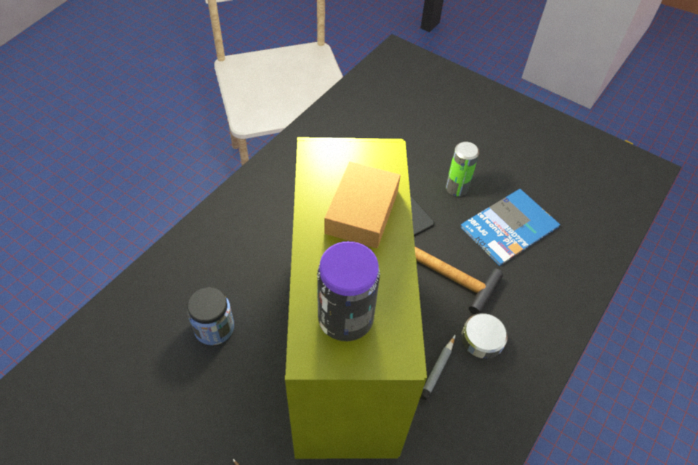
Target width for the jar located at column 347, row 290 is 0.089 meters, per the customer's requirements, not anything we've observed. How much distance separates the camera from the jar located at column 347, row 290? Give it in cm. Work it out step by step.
True size ≈ 7.3 cm
Edges: (318, 291), (377, 291)
Size in pixels = 377 − 318 = 59 px
Focal length ≈ 610 px
Depth = focal length × true size ÷ size in pixels = 610 × 7.3 ÷ 59 = 75.5 cm
